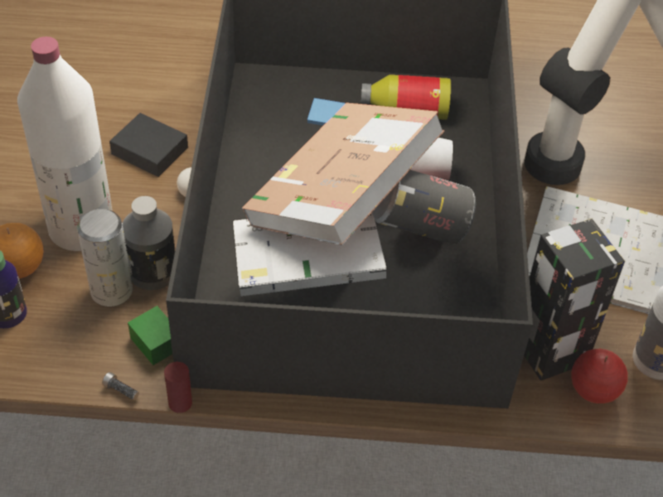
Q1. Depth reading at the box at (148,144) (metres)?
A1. 1.58 meters

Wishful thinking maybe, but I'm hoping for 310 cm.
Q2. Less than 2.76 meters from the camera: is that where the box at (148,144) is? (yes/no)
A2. yes

